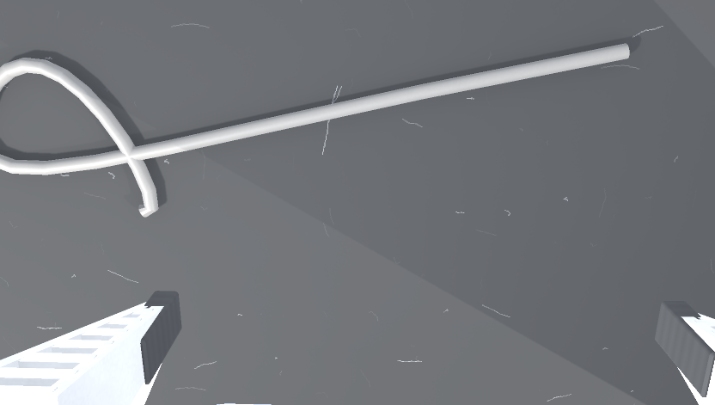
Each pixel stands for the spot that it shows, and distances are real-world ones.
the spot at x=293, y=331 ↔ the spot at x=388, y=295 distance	42 mm
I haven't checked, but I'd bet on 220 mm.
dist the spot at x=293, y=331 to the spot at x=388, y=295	42 mm
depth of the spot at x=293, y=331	251 mm
